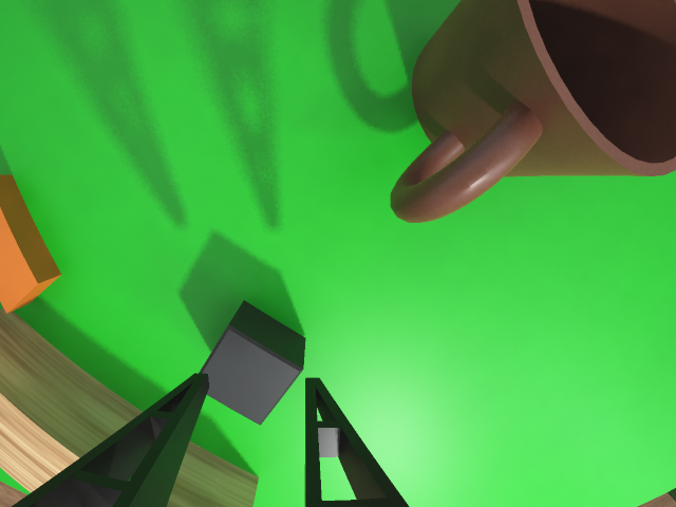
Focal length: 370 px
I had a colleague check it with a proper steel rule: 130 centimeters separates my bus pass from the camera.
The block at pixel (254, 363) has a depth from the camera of 12.4 centimeters.
